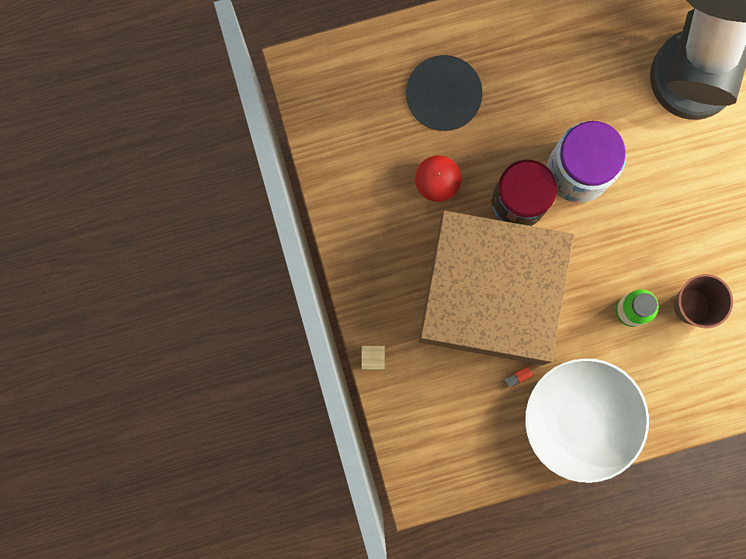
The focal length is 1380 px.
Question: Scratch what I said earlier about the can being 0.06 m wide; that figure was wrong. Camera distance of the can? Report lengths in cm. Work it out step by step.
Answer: Actual span ~ 7.2 cm
Opposite edges: (498, 180), (549, 206)
Span in the image = sqrt((549 - 498)**2 + (206 - 180)**2) = 57 px
Depth = focal length * actual span / span in the image = 1380 * 7.2 / 57 = 174.3 cm
